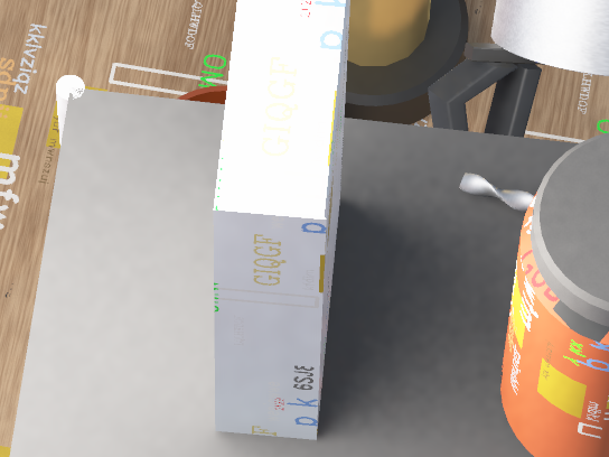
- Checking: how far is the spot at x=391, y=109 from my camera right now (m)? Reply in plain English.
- Estimated at 2.06 metres.
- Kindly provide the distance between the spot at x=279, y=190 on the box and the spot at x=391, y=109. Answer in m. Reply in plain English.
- Close to 0.79 metres.
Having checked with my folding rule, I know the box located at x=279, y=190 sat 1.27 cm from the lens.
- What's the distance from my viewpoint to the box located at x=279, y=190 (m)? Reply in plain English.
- It looks closer to 1.27 metres, so I'd double-check that 1.27 cm.
